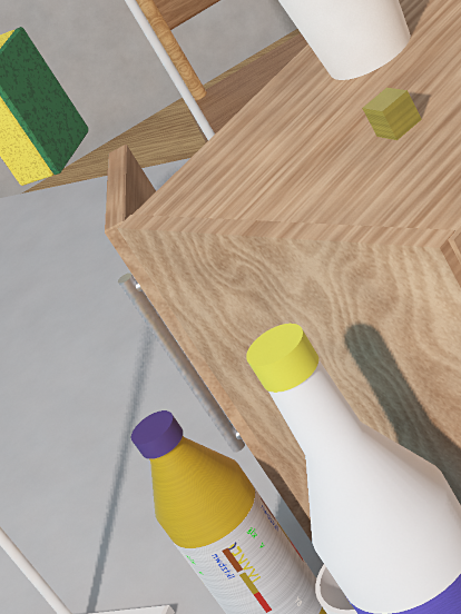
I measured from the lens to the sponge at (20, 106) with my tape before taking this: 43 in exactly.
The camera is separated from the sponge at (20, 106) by 43 in.
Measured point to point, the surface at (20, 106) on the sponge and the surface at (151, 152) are 108.6 in apart.
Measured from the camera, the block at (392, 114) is 30.2 in away.
